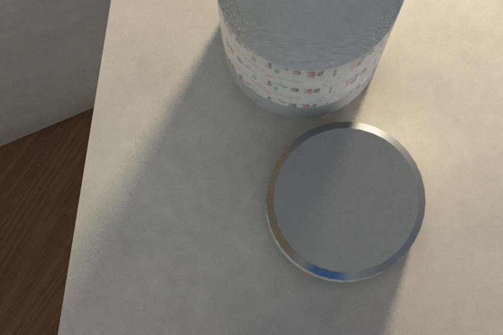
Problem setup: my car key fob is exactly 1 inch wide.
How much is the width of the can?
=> 3.3 inches.
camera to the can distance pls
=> 33.1 inches.
